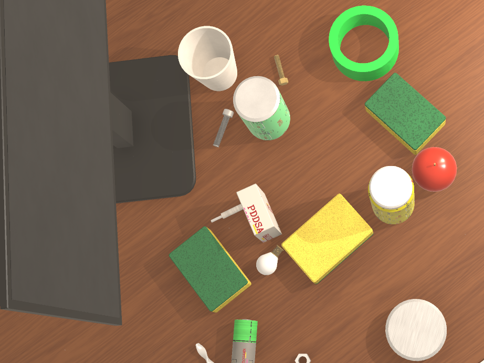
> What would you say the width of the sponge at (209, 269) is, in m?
0.07 m, roughly.
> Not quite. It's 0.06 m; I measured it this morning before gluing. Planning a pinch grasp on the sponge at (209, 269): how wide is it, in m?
0.06 m
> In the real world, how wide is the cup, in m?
0.08 m wide.
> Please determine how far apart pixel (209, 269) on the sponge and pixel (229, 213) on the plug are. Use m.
I get 0.08 m.
